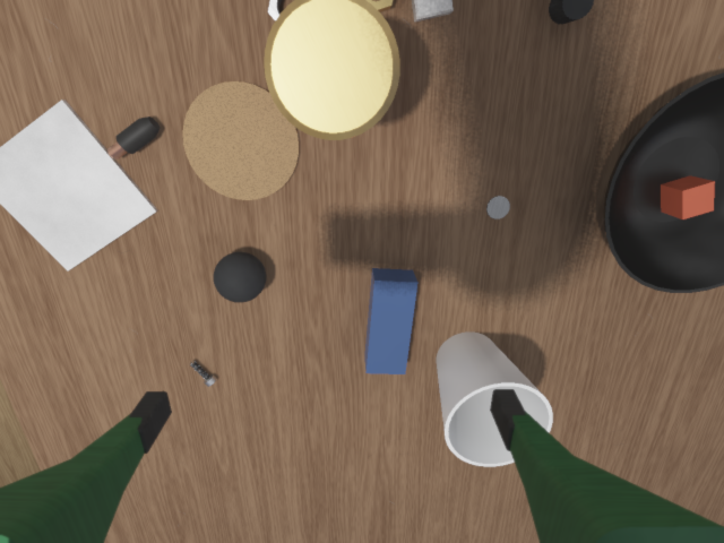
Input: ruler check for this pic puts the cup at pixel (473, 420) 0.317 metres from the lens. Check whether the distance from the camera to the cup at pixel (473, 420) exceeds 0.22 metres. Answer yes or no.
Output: yes
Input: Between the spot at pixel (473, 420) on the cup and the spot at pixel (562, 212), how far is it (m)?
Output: 0.17 metres
